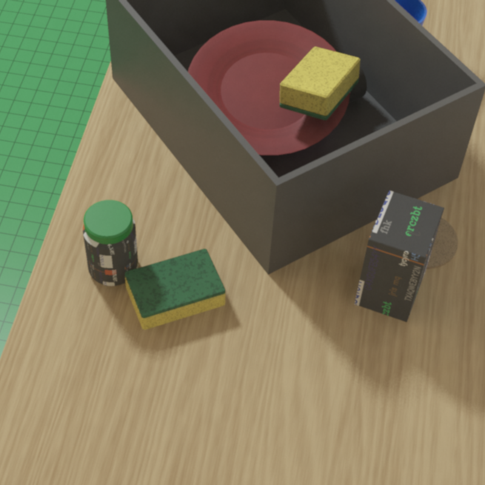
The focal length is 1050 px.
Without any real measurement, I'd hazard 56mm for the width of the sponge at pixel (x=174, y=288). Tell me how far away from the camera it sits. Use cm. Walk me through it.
Physical size ~ 7.4 cm
Edges: (166, 259), (184, 317)
Size in the image = sqrt((184 - 166)**2 + (317 - 259)**2) = 61 px
Distance = focal length * physical size / size in the image = 1050 * 7.4 / 61 = 127.4 cm
